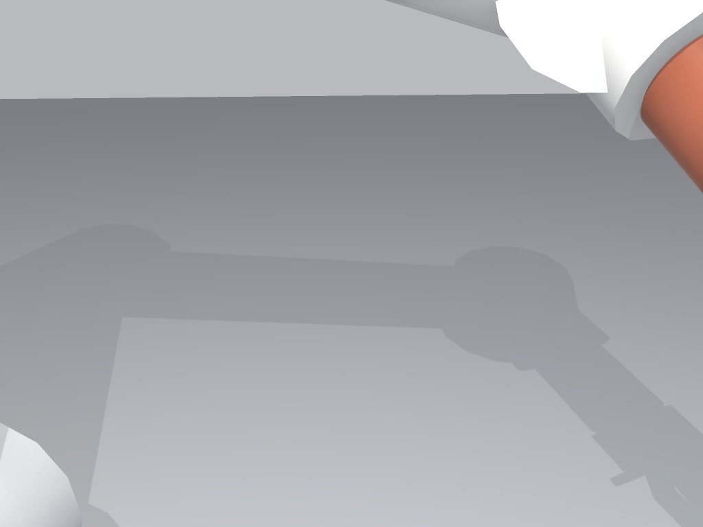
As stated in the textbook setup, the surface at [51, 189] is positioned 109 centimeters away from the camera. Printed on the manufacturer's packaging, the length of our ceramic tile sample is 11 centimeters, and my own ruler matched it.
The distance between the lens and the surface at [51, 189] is 109 centimeters.
